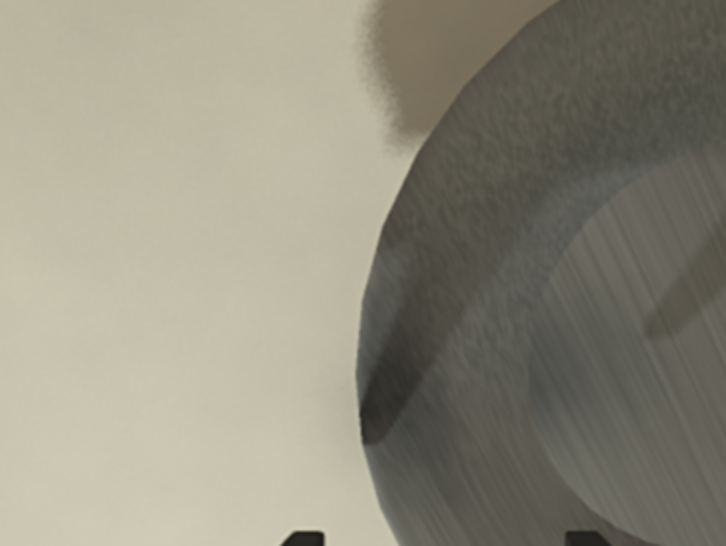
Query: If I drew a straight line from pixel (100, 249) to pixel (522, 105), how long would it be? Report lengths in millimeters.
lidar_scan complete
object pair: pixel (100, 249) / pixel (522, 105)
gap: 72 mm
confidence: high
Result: 72 mm.
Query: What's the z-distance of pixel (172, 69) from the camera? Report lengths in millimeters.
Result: 108 mm.
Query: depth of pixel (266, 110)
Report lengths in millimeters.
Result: 107 mm.
